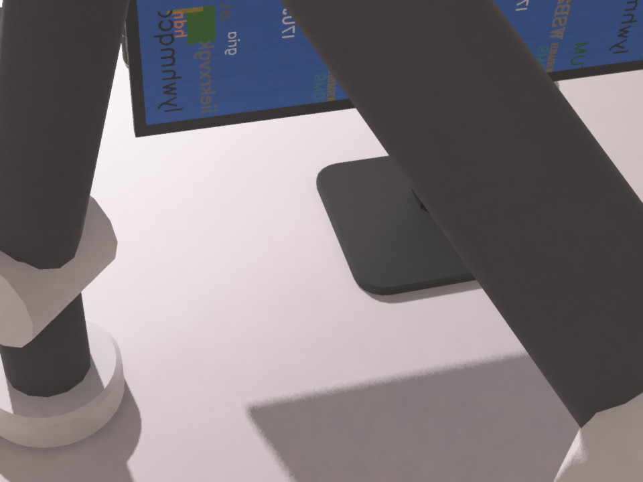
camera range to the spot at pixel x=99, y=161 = 1072 mm.
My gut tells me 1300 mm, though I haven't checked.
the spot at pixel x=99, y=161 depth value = 1072 mm.
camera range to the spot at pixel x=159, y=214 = 1022 mm.
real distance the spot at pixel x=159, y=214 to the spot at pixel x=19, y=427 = 270 mm.
